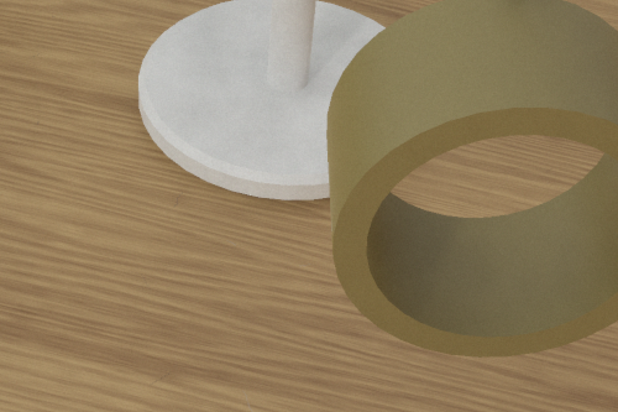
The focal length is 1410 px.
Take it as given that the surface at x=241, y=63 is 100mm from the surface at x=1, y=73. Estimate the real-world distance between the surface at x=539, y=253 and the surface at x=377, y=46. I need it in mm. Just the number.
83

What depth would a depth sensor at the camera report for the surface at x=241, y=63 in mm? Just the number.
588

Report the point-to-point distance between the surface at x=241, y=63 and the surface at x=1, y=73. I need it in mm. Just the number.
100

